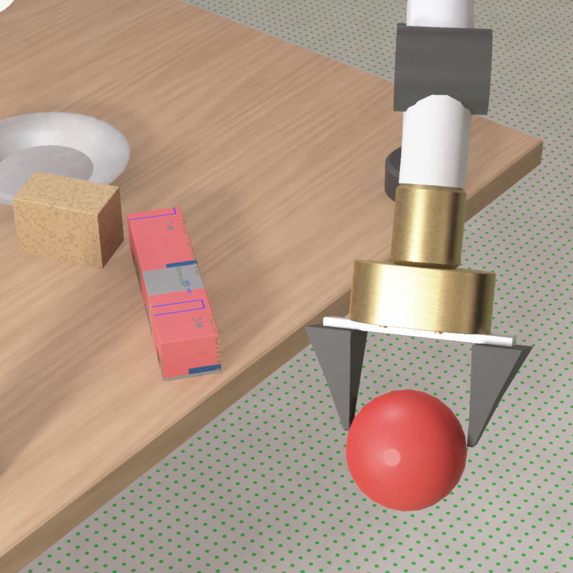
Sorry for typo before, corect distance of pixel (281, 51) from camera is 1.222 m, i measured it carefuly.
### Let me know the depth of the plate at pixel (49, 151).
1.098 m

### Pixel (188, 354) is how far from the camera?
0.89 m

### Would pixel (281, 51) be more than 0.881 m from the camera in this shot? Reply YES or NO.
YES

